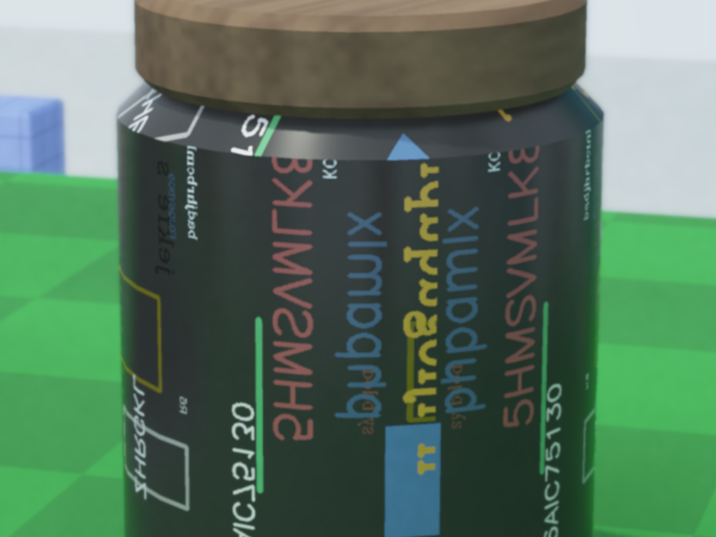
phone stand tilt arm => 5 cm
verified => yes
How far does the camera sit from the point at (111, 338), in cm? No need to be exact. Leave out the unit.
58
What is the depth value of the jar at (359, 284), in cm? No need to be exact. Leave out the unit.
37
